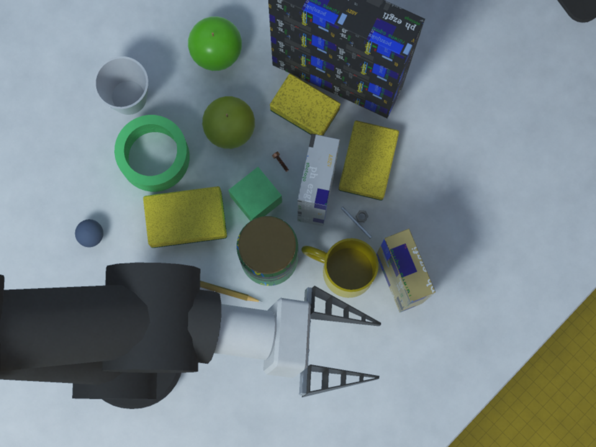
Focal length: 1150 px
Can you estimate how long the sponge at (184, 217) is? The overall length of the sponge at (184, 217) works out to 0.4 feet.
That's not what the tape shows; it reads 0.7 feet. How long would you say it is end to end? The longest visible dimension of the sponge at (184, 217) is 0.7 feet.
